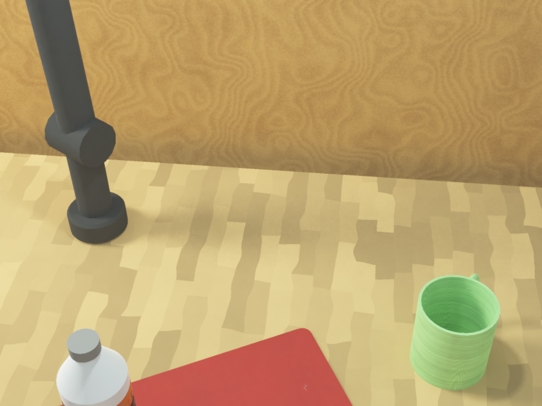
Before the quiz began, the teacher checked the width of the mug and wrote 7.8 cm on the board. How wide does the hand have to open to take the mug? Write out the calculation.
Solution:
Actual size ~ 7.8 cm (from the question)
No estimate is needed, so the answer is 7.8 cm.
